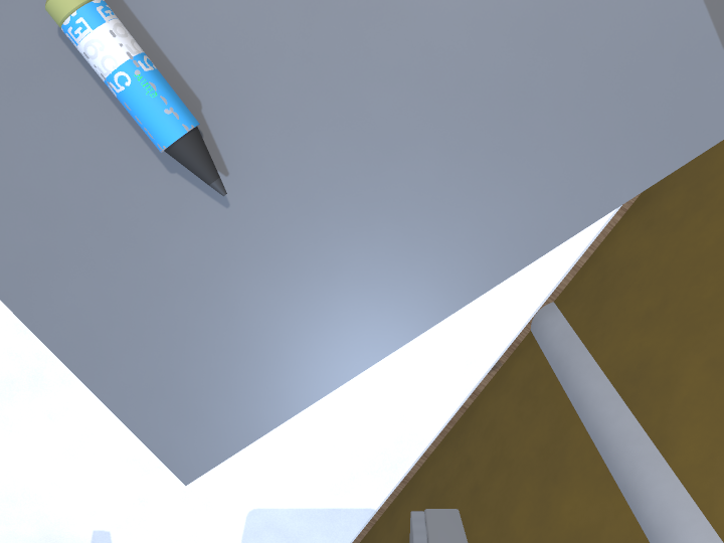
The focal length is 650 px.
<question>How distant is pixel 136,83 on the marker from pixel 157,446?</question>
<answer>~16.9 cm</answer>
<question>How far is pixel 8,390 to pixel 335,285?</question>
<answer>~16 cm</answer>
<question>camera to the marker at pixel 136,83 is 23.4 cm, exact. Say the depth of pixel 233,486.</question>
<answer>~31.8 cm</answer>
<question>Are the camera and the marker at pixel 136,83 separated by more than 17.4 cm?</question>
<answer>Yes</answer>
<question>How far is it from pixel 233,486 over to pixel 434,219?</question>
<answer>~16.4 cm</answer>
